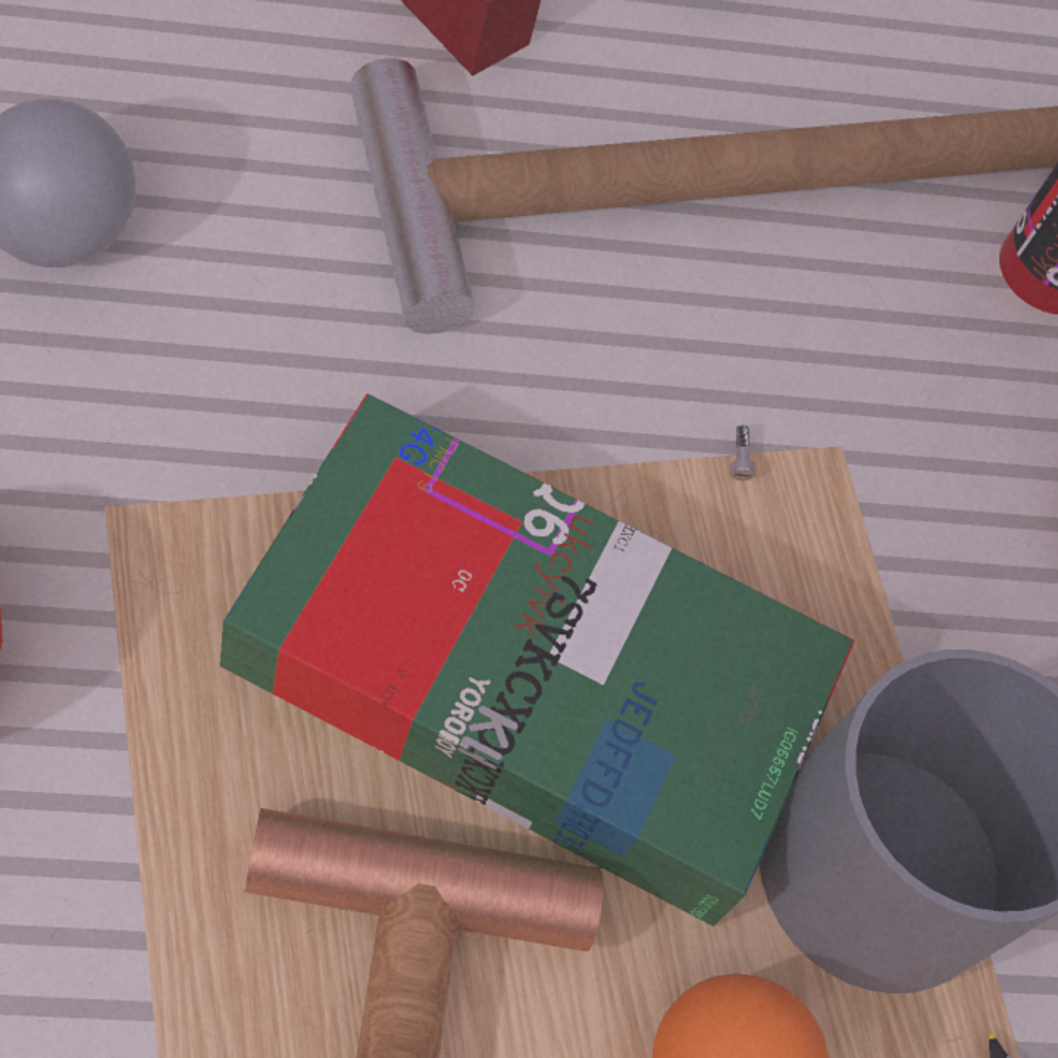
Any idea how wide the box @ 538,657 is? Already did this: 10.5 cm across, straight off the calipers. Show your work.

Physical size = 10.5 cm (your figure)
Answer: 10.5 cm
